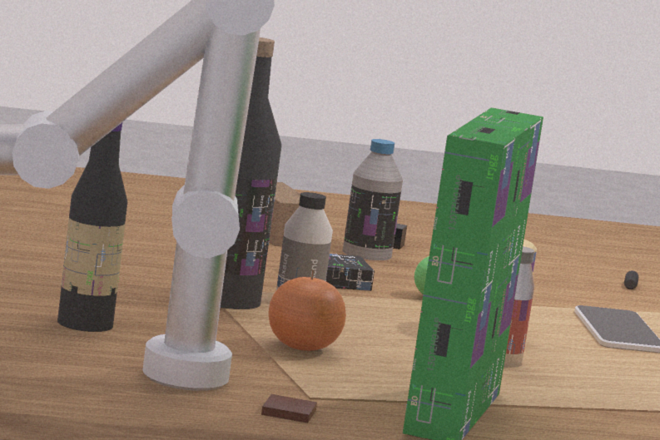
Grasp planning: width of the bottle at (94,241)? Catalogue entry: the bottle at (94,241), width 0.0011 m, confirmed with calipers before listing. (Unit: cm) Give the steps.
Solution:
0.0011 m can't be right, so I'll go by the picture.
Depth: about 253.1 cm
Opposite edges: (68, 223), (124, 229)
Apparent span = sqrt((124 - 68)^2 + (229 - 223)^2) = 56 px
Focal length: about 2410 px
Real span = depth * apparent span / focal length = 253.1 * 56 / 2410 = 5.9 cm
